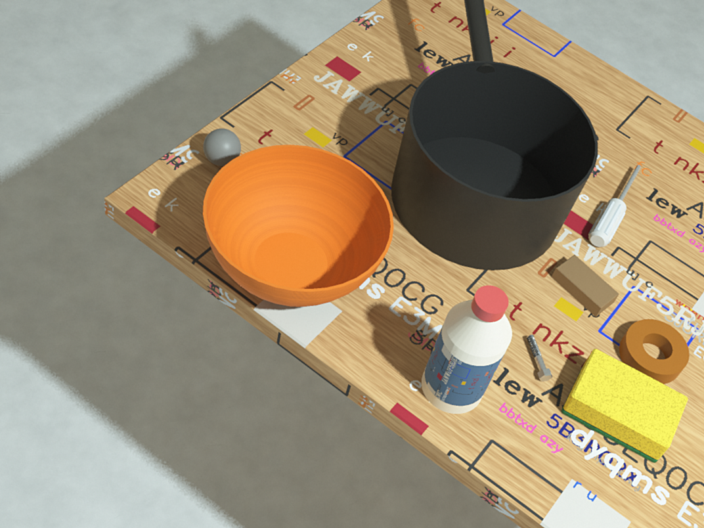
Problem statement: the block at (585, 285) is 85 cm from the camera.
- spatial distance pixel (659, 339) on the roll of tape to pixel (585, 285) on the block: 7 cm
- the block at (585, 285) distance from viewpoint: 85 cm
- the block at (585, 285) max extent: 5 cm
